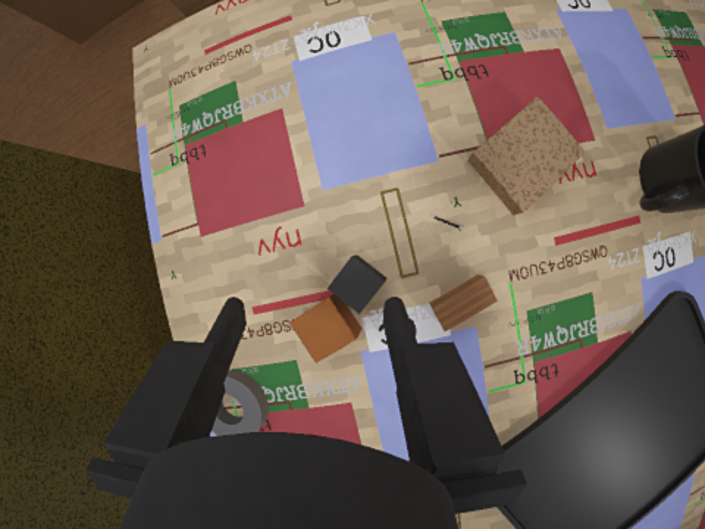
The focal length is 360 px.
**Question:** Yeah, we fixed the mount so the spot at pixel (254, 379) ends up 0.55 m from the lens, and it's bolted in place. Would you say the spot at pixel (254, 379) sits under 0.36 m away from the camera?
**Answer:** No.

